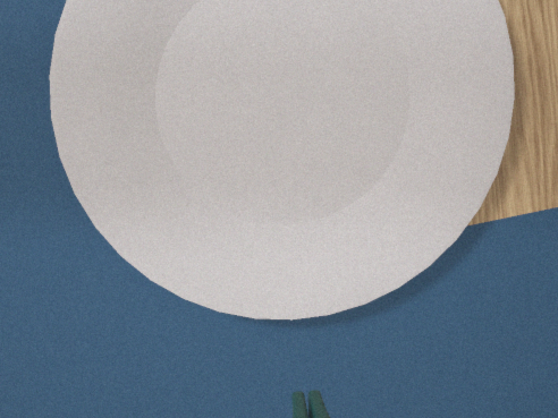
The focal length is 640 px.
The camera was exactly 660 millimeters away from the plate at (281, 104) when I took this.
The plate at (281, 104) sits 660 millimeters from the camera.
